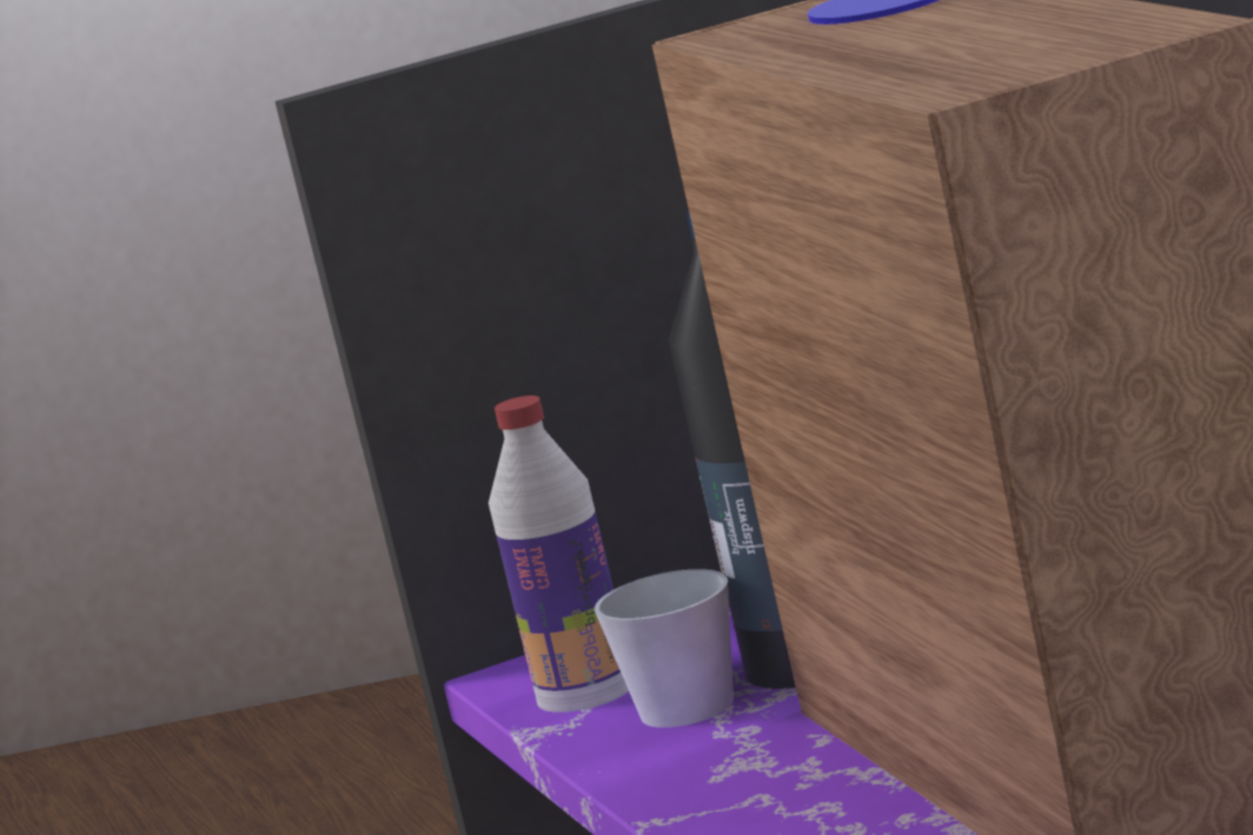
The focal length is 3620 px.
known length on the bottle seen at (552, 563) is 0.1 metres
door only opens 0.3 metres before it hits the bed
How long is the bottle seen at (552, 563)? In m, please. The true length of the bottle seen at (552, 563), not its pixel size, is 0.1 metres.
